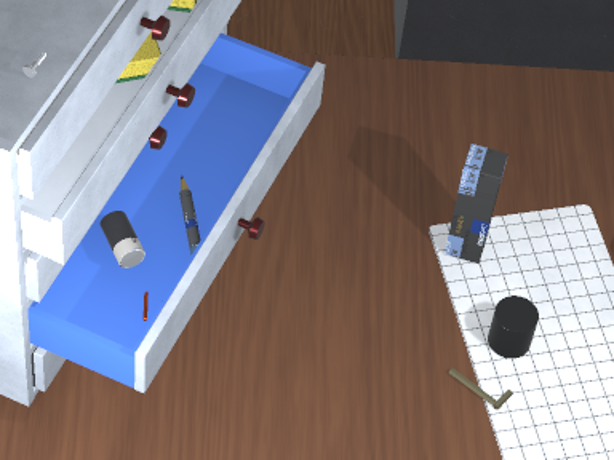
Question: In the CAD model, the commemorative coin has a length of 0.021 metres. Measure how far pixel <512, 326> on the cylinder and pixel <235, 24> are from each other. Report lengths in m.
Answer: Roughly 1.7 metres.

